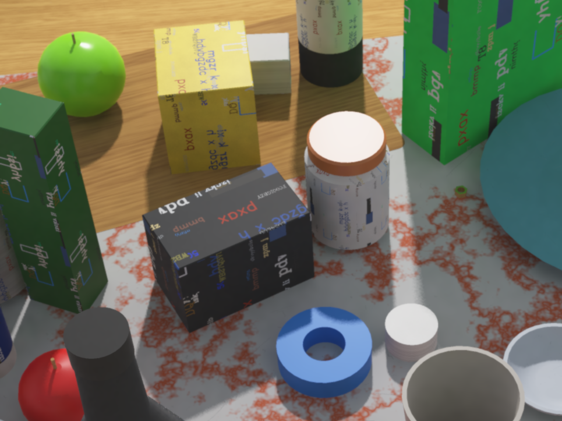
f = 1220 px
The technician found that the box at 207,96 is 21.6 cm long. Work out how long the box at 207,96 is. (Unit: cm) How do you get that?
Real span = 21.6 cm (from the question)
So the length is 21.6 cm.
